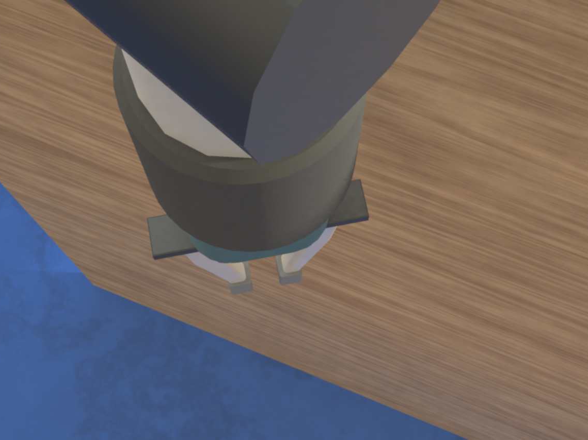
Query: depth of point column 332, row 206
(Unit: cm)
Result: 29.6
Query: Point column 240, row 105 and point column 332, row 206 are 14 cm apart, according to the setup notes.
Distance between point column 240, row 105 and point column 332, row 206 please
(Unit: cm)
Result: 14
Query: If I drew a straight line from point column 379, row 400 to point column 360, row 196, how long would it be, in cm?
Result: 104.8
